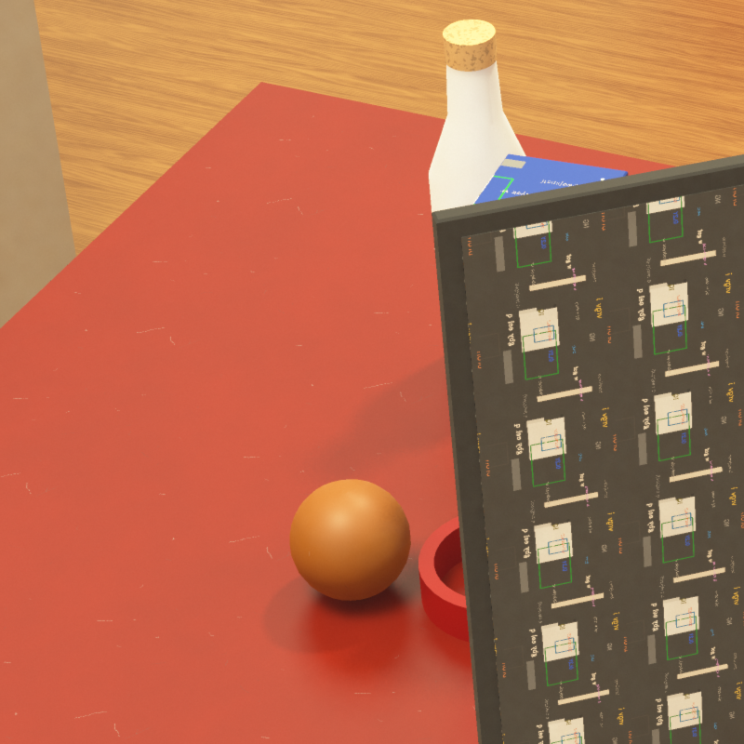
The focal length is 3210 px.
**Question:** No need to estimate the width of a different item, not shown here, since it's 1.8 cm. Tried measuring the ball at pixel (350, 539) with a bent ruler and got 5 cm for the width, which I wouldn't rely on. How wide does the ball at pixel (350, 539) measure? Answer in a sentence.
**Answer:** For the ball at pixel (350, 539), the width is 7 cm.

